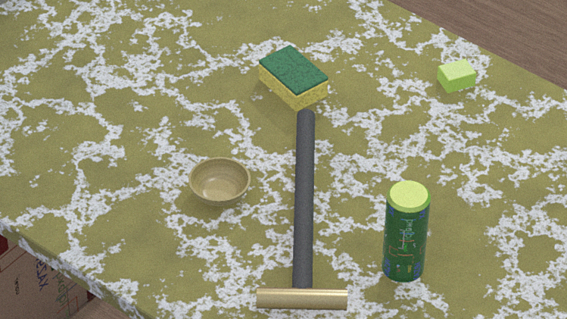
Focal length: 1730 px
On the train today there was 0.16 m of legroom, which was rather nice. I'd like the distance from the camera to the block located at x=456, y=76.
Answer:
I'd estimate 2.38 m.
